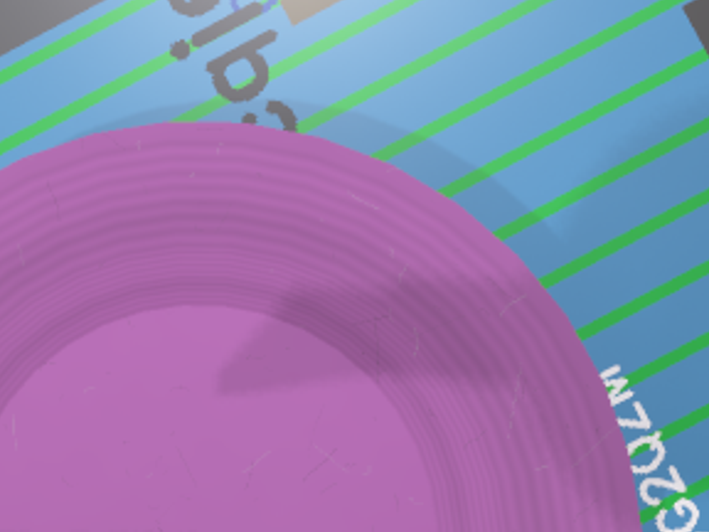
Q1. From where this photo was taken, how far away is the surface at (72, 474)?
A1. Depth: 0.208 m.

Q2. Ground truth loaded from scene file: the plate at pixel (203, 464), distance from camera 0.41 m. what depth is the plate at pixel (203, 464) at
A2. Depth: 0.41 m.

